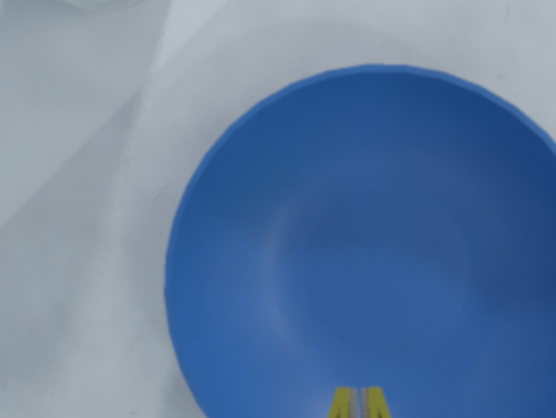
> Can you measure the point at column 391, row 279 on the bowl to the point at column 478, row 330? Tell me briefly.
Approximately 4.5 centimeters.
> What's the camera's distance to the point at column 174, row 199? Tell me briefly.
Looks like 31.5 centimeters.
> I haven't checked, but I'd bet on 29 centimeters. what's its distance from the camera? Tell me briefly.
Roughly 31.5 centimeters from the viewpoint.
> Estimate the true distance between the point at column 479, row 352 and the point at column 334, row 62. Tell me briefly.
Somewhere around 15 centimeters.
